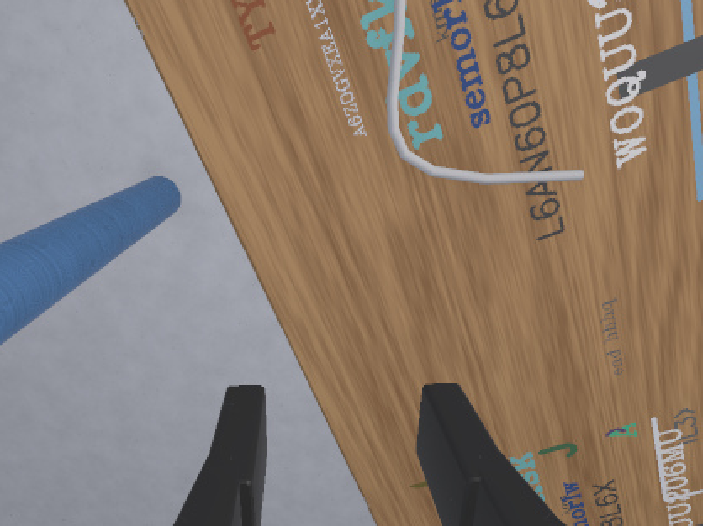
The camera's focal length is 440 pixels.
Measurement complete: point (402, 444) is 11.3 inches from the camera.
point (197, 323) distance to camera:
41.5 inches
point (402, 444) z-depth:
11.3 inches
